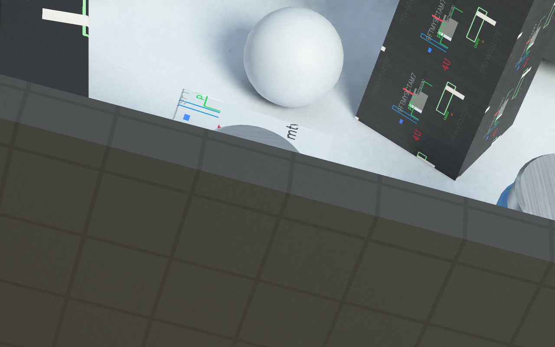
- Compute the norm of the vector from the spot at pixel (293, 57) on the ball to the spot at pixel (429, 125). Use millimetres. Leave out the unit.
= 88
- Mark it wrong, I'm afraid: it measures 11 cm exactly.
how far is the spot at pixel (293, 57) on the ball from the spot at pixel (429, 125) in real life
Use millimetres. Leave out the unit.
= 110
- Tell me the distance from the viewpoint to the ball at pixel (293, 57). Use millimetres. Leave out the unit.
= 1340
